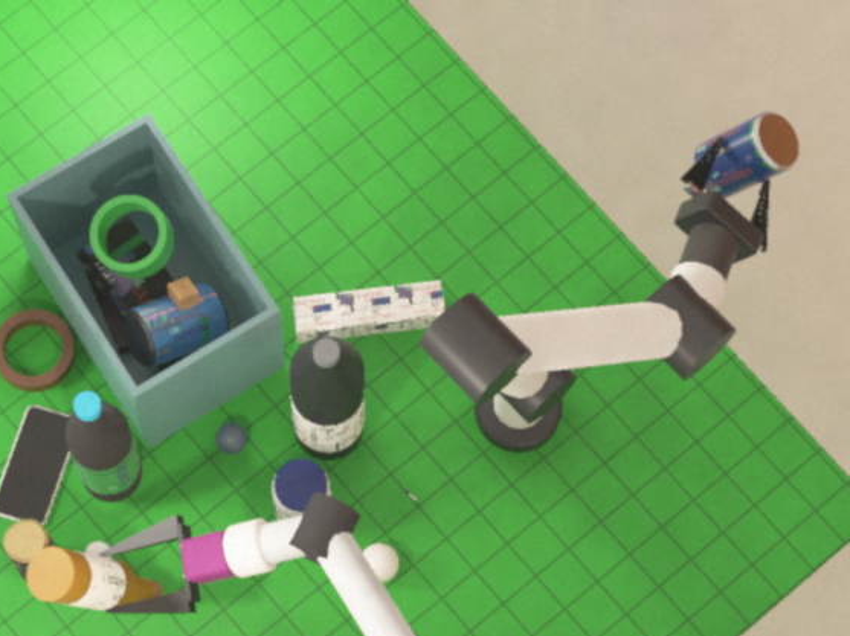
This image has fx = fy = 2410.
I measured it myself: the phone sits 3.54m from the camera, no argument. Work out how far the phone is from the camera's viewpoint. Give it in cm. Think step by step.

Depth: about 354.0 cm (from the question)
Answer: 354.0 cm
